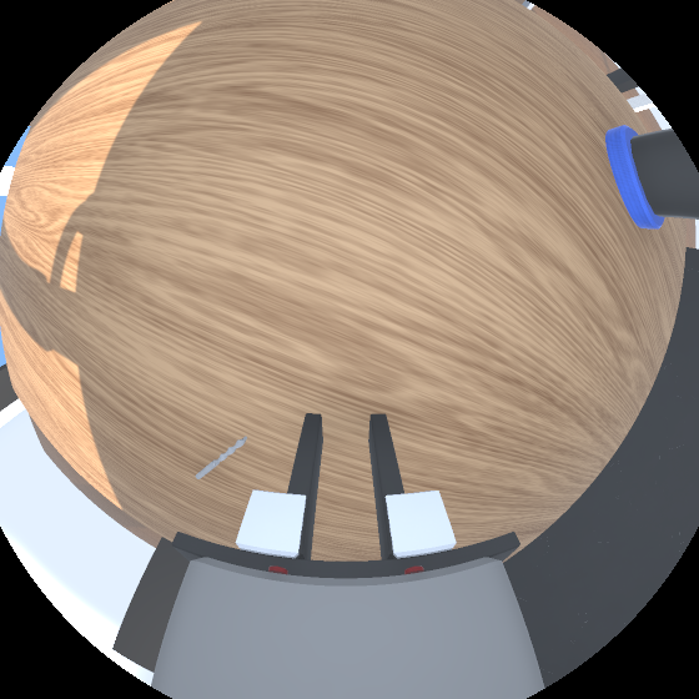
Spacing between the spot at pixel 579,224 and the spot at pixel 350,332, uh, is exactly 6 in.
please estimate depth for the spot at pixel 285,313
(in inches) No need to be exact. Around 4 in
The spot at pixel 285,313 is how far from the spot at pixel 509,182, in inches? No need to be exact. Around 5 in
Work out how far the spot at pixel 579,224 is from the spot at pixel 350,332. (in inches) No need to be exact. 6 in
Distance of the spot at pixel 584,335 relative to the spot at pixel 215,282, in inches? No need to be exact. Around 8 in
